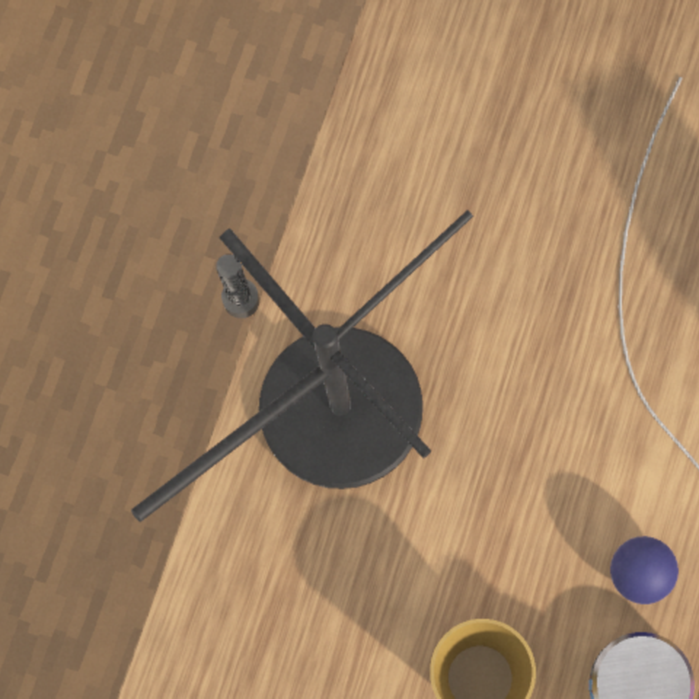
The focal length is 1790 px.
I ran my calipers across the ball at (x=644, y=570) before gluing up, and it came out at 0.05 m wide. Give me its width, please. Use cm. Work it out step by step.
Real size ≈ 5.0 cm (your figure)
Answer: 5.0 cm
